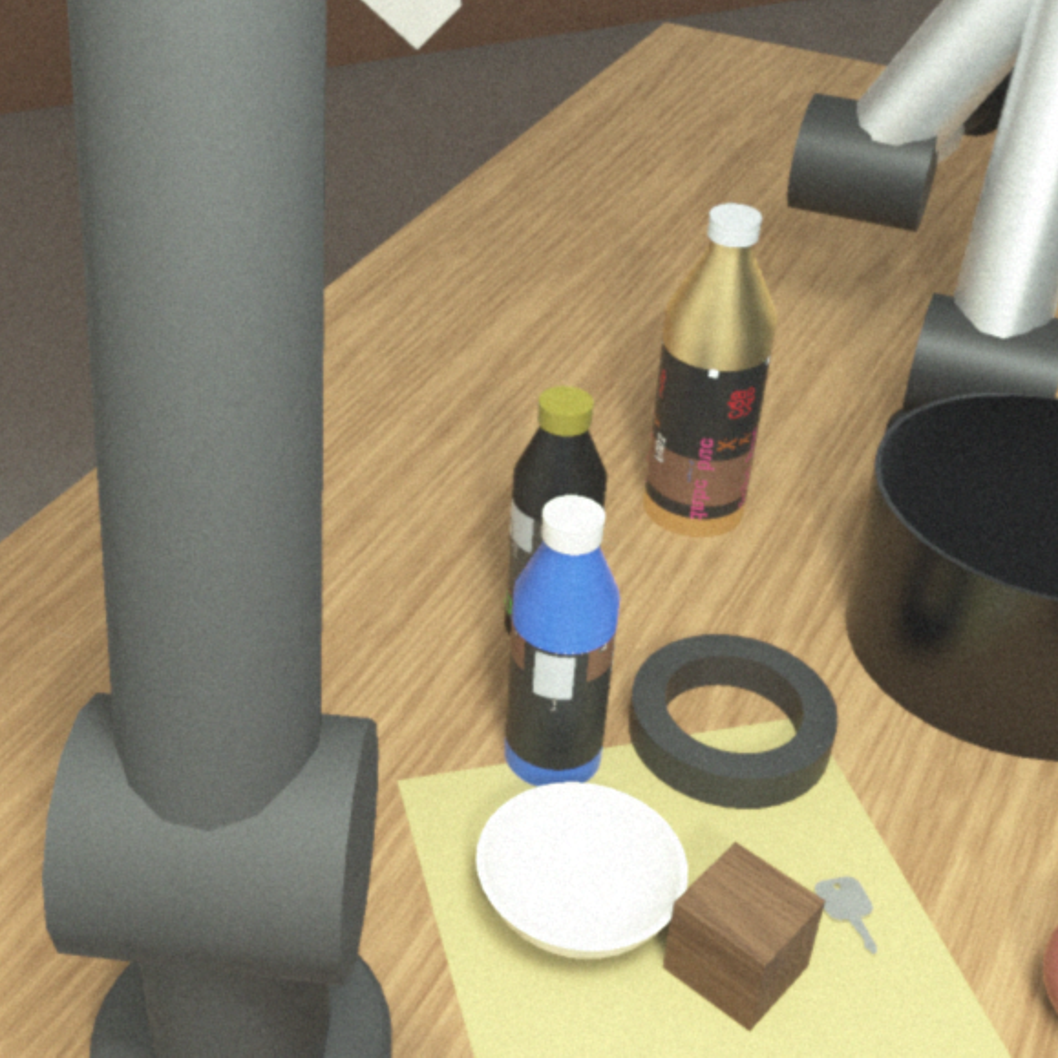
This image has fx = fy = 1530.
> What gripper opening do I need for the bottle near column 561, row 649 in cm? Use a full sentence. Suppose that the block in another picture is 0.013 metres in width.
The true width of the bottle near column 561, row 649 is 5.1 centimetres.
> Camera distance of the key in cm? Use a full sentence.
The range from the camera to the key is 76.6 centimetres.
